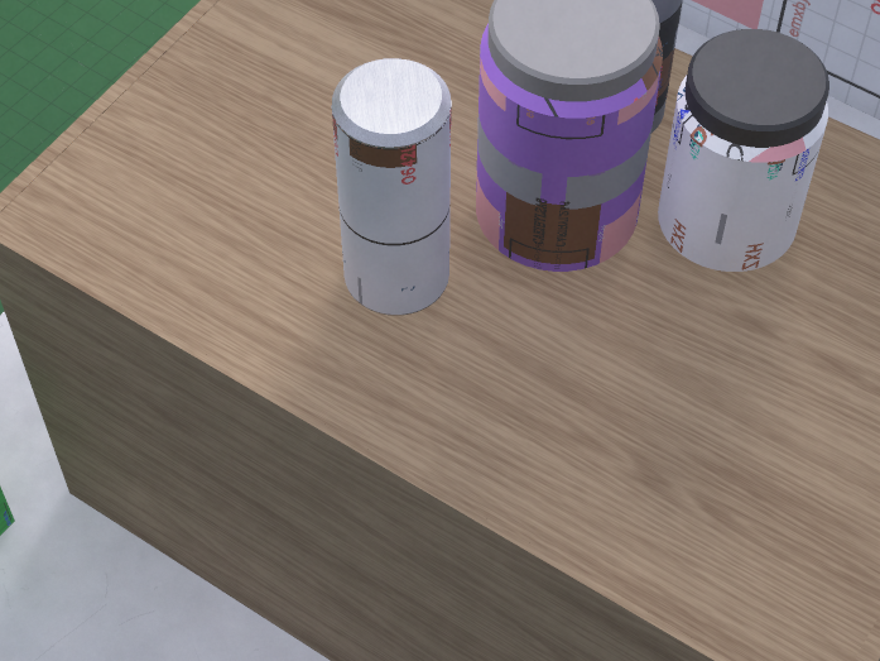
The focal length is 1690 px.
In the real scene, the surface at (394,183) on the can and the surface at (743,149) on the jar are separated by 16 centimetres, point to point.
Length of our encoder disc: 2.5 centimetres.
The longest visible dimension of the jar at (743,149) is 12 centimetres.
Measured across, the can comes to 5 centimetres.
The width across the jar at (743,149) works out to 7 centimetres.
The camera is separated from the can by 75 centimetres.
